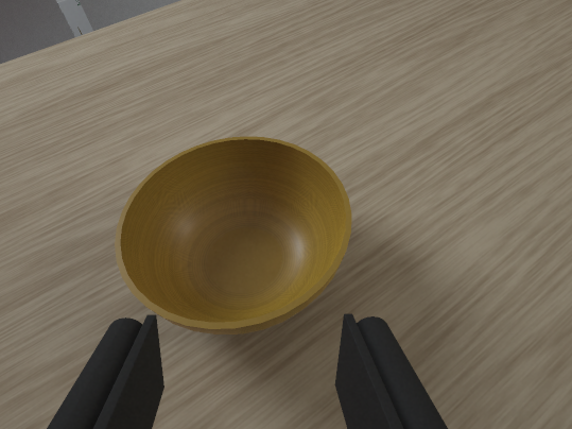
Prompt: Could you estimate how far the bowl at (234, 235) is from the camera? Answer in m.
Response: Roughly 0.232 m from the viewpoint.

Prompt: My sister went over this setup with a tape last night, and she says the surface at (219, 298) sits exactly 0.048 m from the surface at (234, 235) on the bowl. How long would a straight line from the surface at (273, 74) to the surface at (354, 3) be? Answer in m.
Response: It comes to 0.189 m.

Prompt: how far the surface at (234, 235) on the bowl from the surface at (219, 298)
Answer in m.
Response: It comes to 0.048 m.

